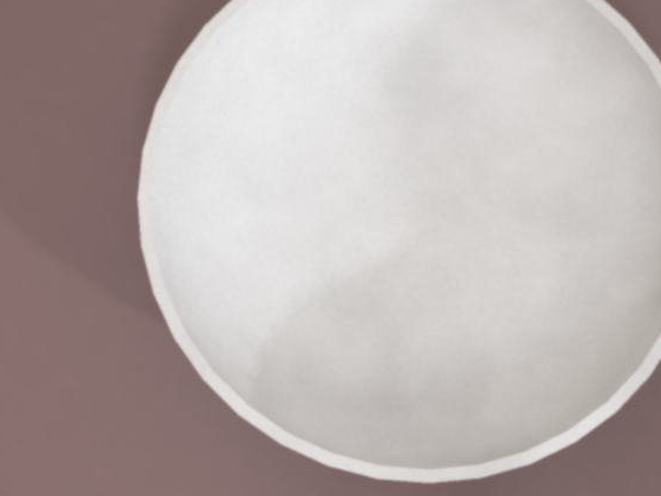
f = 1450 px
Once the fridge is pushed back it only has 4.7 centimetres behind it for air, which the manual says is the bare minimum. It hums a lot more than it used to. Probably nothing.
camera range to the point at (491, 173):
38.7 centimetres
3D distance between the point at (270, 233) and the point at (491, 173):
6.1 centimetres
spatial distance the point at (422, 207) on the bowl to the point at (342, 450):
7.3 centimetres
